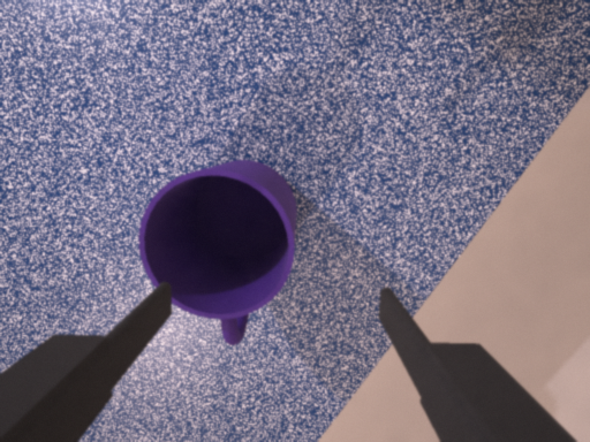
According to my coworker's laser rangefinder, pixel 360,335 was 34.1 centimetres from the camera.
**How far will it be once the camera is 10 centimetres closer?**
24.1 centimetres

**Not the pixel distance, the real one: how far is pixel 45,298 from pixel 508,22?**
47.7 centimetres

